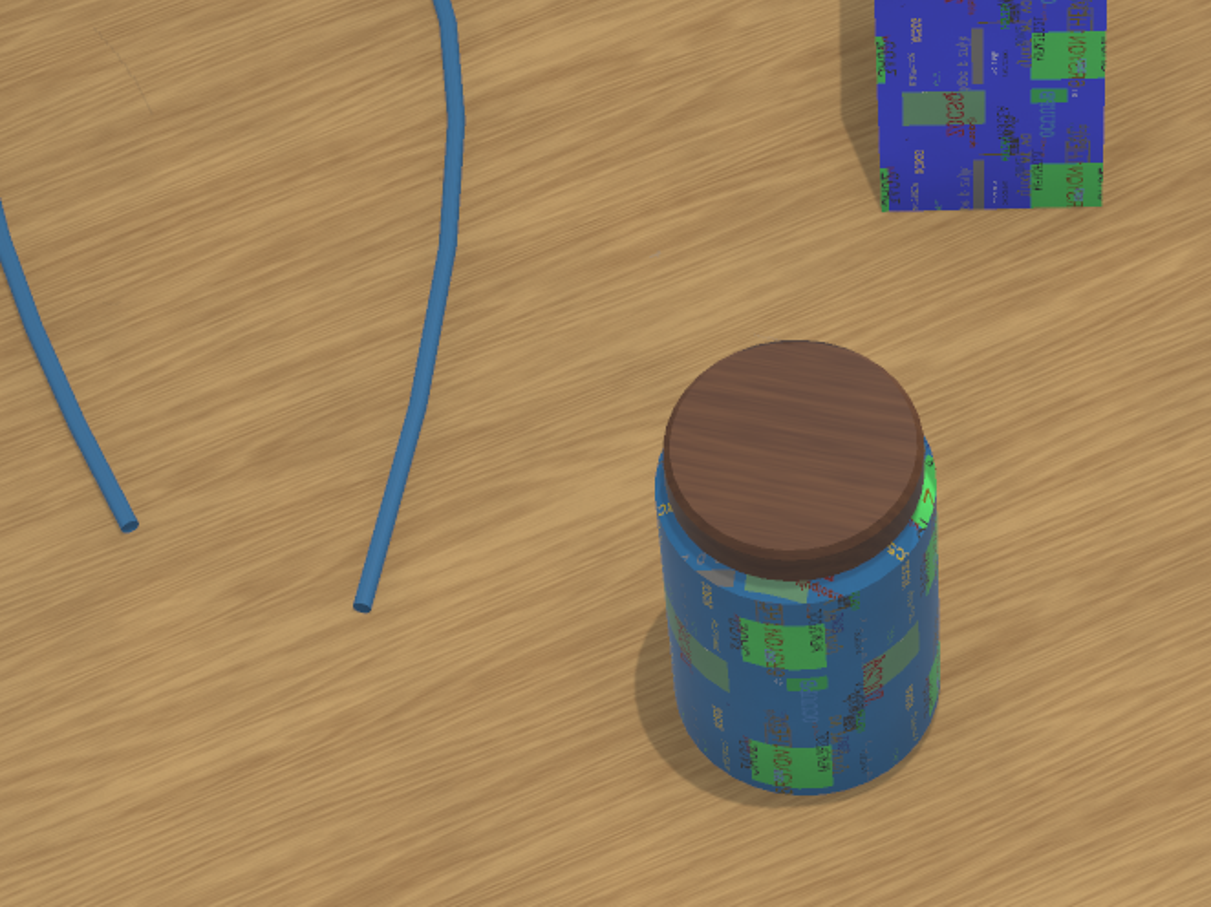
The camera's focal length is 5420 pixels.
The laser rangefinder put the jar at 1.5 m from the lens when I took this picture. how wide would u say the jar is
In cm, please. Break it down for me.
Depth ≈ 150.0 cm (as stated)
Endpoints: (663, 571), (937, 563)
Size in pixels = sqrt((937 - 663)^2 + (571 - 563)^2) = 274 px
True size = depth * size in pixels / focal length = 150.0 * 274 / 5420 = 7.6 cm
